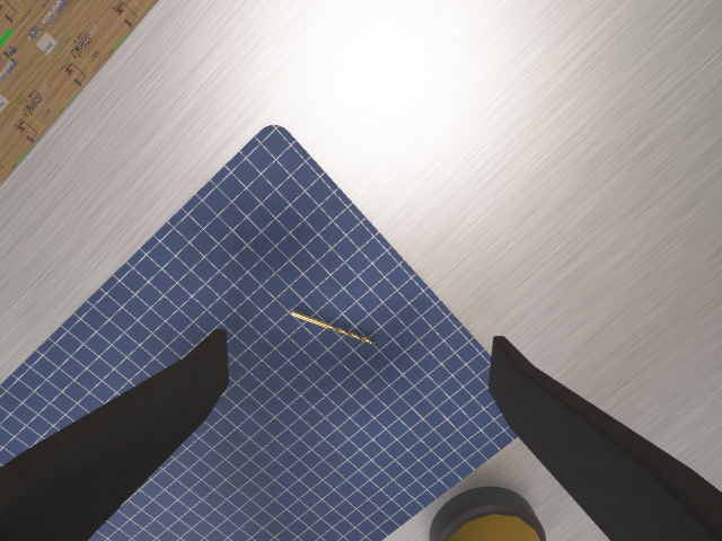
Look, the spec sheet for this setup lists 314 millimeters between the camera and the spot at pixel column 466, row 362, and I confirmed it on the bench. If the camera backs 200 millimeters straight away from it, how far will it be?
514 millimeters
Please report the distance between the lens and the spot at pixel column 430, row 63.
260 millimeters
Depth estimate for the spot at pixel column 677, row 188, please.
290 millimeters
